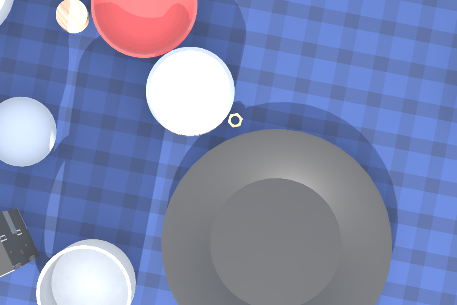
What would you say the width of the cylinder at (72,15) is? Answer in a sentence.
Width-wise, the cylinder at (72,15) comes in at 0.03m.
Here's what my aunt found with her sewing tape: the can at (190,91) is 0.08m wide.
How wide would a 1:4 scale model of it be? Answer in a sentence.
That comes to 0.02m.
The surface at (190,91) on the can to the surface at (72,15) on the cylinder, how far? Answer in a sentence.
Taking depth into account, the surface at (190,91) on the can and the surface at (72,15) on the cylinder are 0.13m apart.
